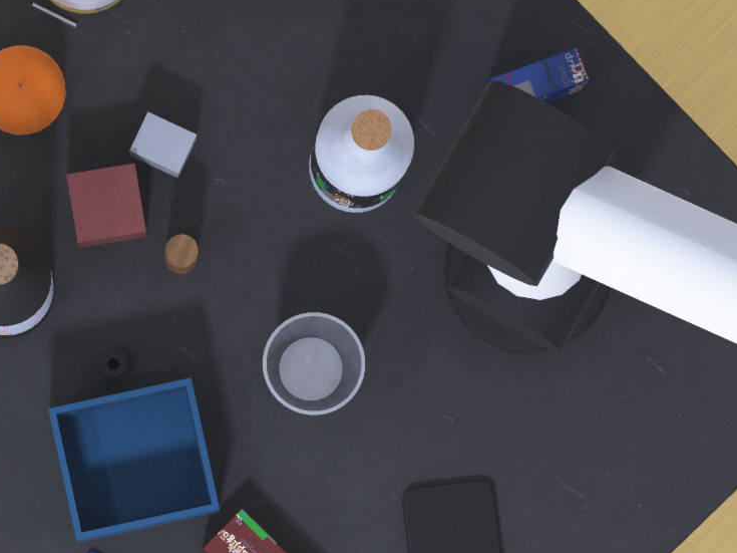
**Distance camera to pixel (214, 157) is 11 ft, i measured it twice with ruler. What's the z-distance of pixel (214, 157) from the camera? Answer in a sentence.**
The z-distance from the camera to pixel (214, 157) is 11 ft.

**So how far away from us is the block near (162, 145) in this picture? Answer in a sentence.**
Along the camera's viewing axis, the block near (162, 145) is 10.9 ft out.

